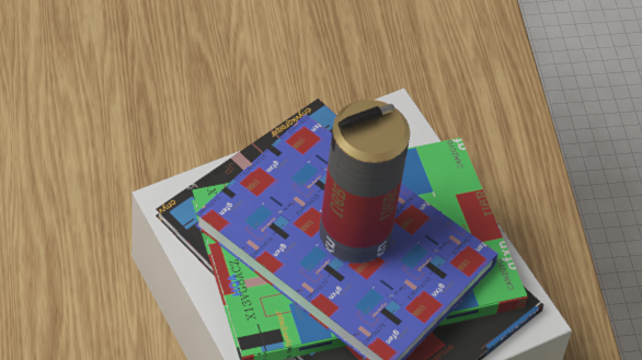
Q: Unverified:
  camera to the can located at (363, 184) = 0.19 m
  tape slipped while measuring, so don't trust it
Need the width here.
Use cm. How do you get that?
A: Depth ≈ 134.2 cm
Endpoints: (327, 176), (399, 186)
Size in the image = √((399 - 327)² + (186 - 176)²) = 73 px
Focal length ≈ 1930 px
Physical size = depth × size in the image / focal length = 134.2 × 73 / 1930 = 5.1 cm
